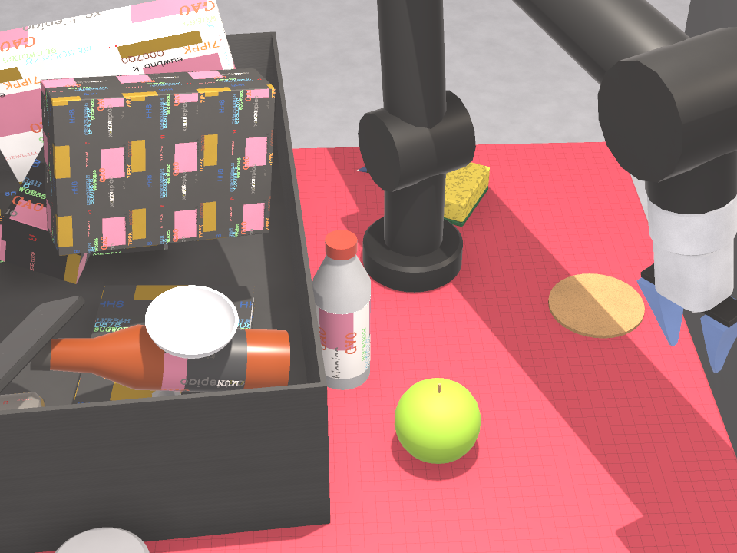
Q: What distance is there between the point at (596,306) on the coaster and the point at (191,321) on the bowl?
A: ~450 millimeters
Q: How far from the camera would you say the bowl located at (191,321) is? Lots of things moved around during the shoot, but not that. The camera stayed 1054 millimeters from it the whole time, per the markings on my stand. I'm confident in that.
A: 1054 millimeters
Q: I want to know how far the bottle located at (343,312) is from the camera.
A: ~1085 millimeters
